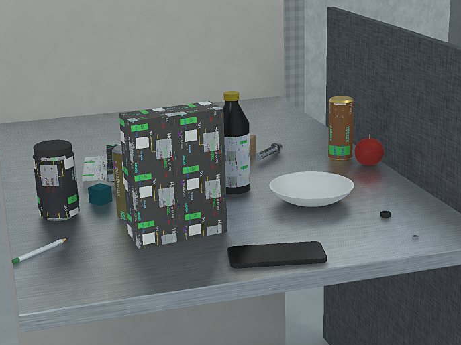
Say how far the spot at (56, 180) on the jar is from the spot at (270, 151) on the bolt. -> ~54 cm.
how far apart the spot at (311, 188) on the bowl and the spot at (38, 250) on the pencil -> ~56 cm.
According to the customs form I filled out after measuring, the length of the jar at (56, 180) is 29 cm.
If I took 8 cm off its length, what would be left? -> 21 cm.
